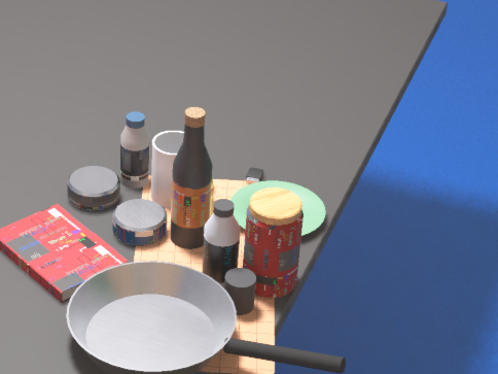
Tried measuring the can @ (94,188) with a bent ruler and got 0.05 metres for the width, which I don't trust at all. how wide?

0.08 metres.

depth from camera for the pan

2.07 metres.

